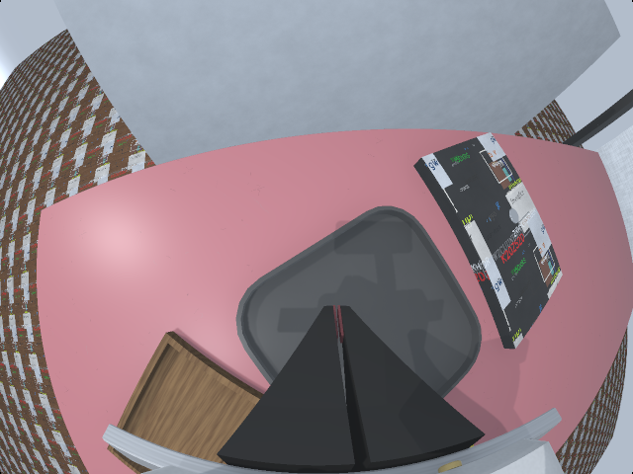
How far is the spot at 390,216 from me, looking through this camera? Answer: About 21.8 centimetres.
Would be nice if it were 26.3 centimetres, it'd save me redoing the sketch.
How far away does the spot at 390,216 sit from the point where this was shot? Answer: About 21.8 centimetres.
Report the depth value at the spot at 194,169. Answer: About 20.7 centimetres.
